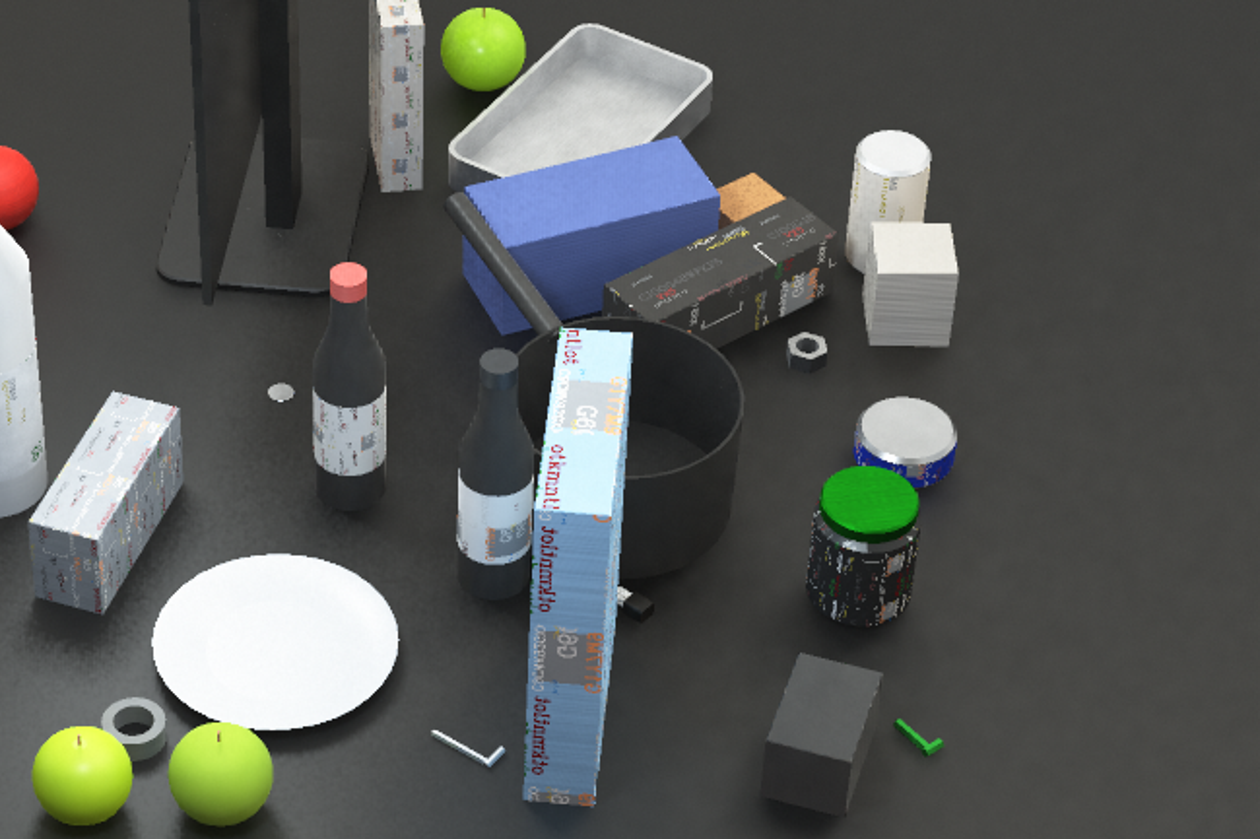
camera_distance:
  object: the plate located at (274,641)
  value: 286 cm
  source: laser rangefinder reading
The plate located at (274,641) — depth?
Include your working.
Depth ≈ 286.0 cm, as given
No estimate is needed, so the answer is 286.0 cm.
